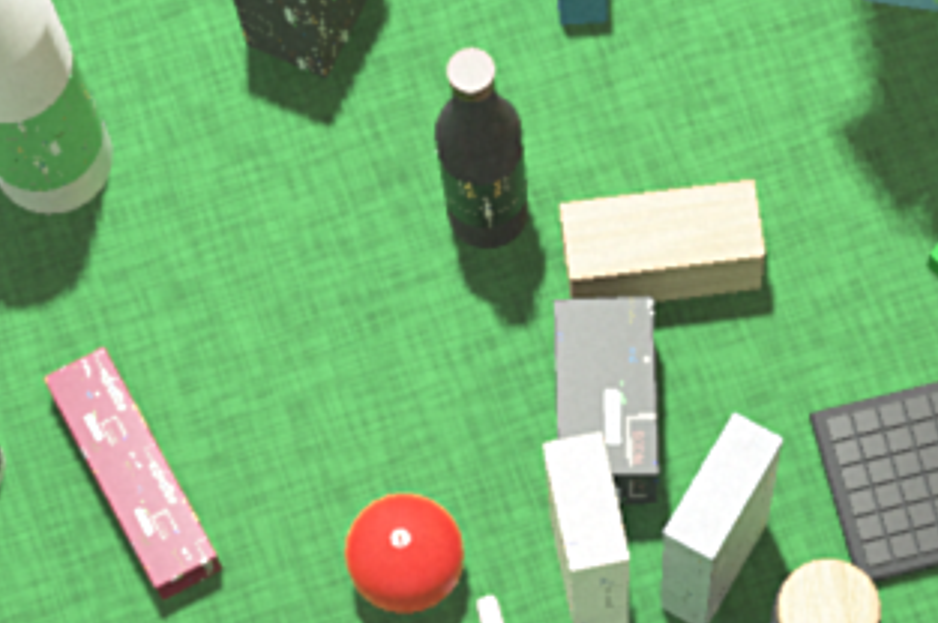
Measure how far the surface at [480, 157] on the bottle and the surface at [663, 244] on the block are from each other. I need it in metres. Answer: I'd say 0.15m.
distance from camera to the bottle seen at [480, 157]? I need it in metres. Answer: I'd say 1.84m.
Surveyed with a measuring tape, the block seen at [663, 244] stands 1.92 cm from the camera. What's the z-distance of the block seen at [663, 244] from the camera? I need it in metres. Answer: I think there's been a mix-up: it looks like 1.92m, not 1.92 cm.
